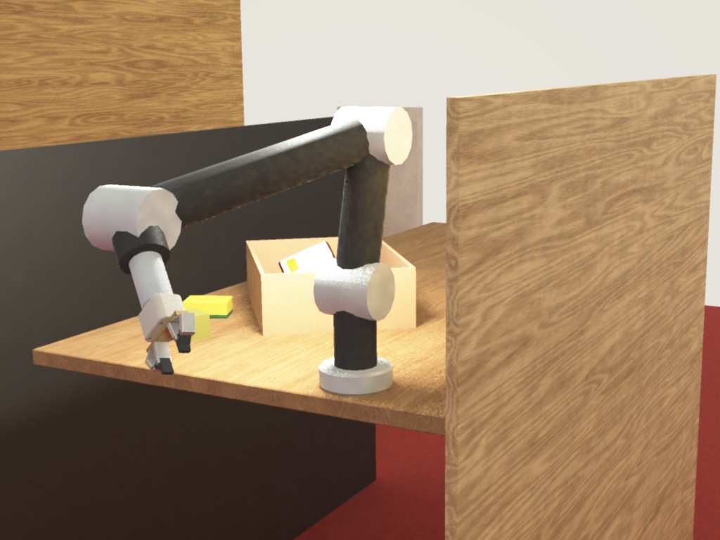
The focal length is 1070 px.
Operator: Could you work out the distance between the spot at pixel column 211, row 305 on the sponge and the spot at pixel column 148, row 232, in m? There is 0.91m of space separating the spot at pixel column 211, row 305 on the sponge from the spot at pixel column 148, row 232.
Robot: 0.91m
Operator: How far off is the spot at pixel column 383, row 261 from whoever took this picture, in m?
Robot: about 2.73m
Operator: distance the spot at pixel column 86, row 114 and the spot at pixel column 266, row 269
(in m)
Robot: about 4.95m
